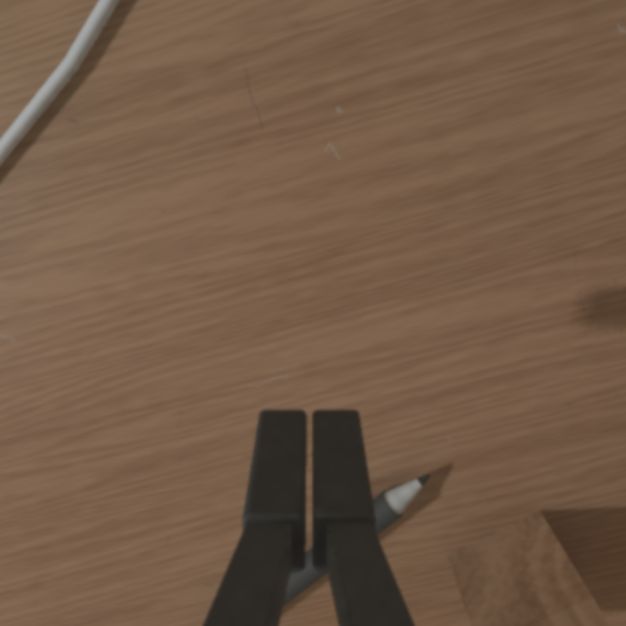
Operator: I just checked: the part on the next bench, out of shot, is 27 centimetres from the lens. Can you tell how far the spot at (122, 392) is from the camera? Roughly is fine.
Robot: 17 centimetres
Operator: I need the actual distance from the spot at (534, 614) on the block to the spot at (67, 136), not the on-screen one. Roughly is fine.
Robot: 19 centimetres
